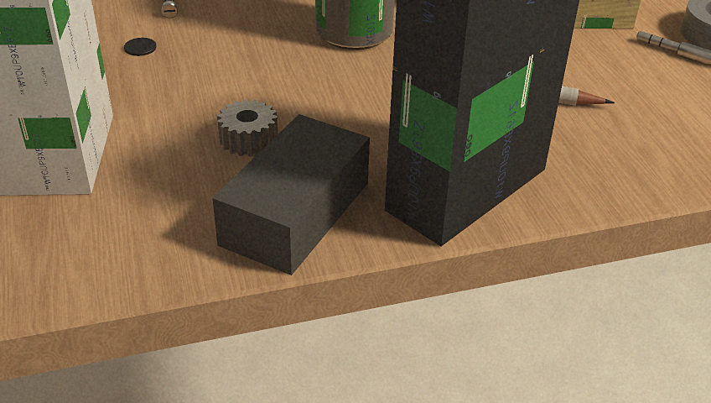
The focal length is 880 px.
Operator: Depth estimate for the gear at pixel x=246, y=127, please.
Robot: Roughly 19.4 in
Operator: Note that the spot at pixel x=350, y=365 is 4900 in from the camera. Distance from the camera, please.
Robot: That 4900 in doesn't fit this picture. I'd estimate 58.3 in.
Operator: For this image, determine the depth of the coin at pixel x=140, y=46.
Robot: Roughly 23 in
